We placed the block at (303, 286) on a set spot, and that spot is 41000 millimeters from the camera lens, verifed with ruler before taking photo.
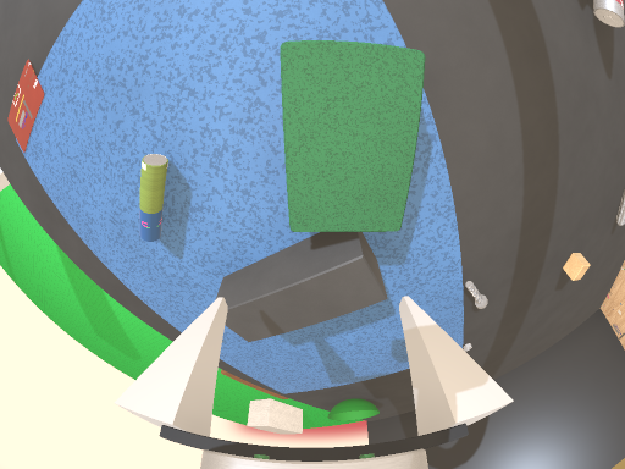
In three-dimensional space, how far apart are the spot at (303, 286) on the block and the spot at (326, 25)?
151 millimeters
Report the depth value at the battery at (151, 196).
137 millimeters
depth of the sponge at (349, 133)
105 millimeters
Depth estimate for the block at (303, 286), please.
I think there's been a mix-up: it looks like 147 millimeters, not 41000 millimeters.
